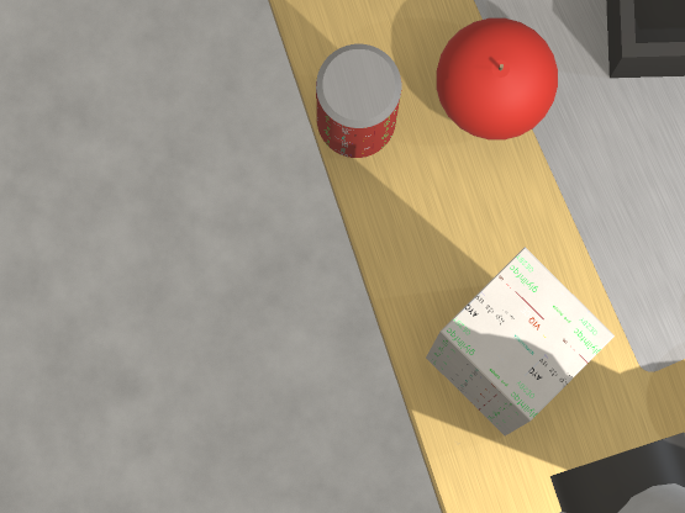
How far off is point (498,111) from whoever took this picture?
5 ft
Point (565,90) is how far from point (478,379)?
1 ft
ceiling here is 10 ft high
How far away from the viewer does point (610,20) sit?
6 ft
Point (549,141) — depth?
6 ft
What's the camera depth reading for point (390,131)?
6 ft
